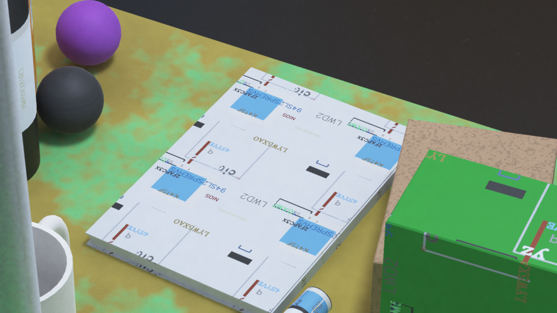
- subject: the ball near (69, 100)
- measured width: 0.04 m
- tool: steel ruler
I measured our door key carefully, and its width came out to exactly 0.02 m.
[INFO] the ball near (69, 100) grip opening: 0.04 m.
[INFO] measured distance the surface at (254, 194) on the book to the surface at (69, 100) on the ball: 0.13 m.
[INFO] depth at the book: 1.24 m.
